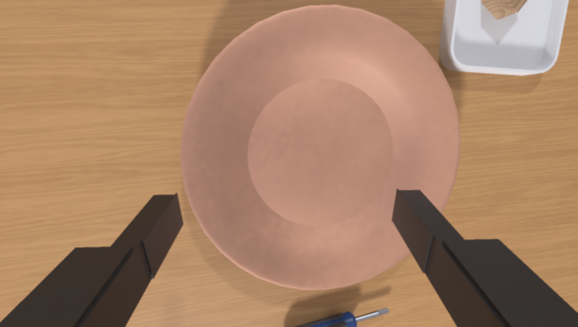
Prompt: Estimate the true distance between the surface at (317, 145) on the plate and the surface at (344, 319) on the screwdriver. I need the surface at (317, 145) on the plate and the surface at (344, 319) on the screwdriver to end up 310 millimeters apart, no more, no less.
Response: Approximately 153 millimeters.

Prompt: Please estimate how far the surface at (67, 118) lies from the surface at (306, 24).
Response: Approximately 179 millimeters.

